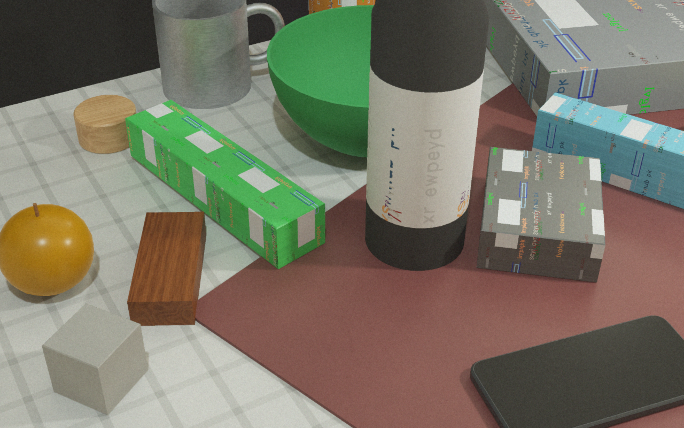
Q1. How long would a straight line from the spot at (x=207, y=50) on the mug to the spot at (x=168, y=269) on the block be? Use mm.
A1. 257 mm

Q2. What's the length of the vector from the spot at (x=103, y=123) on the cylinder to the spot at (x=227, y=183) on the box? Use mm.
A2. 156 mm

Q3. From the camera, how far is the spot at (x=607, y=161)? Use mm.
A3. 766 mm

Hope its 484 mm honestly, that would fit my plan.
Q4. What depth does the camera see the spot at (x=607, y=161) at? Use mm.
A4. 766 mm

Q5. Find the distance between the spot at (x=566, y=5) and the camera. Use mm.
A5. 927 mm

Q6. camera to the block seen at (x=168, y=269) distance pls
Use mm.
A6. 658 mm

